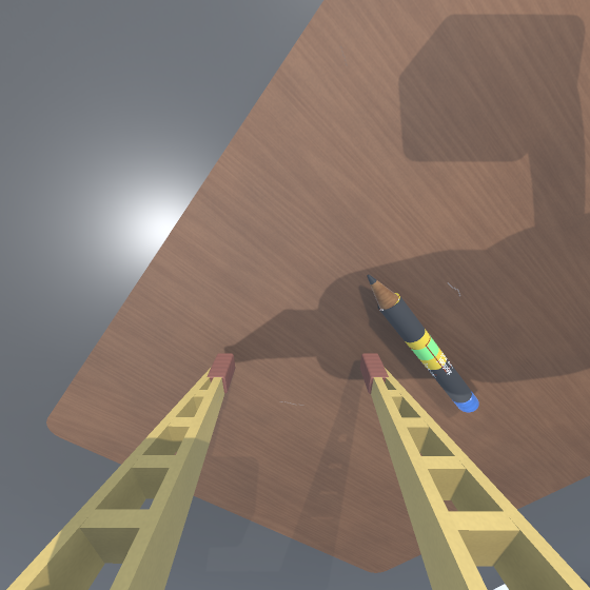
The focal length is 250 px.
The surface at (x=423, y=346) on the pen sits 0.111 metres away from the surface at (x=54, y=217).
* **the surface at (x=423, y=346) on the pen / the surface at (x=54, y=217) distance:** 0.111 metres
